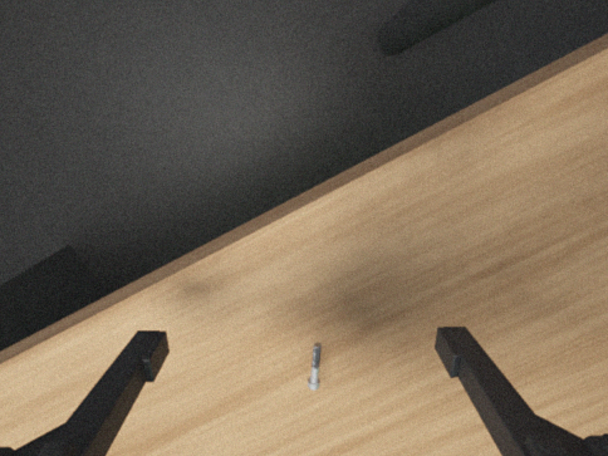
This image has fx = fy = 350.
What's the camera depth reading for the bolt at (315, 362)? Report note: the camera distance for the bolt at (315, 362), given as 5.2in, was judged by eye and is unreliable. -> About 6.8in
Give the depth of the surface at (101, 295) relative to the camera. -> About 45.2in
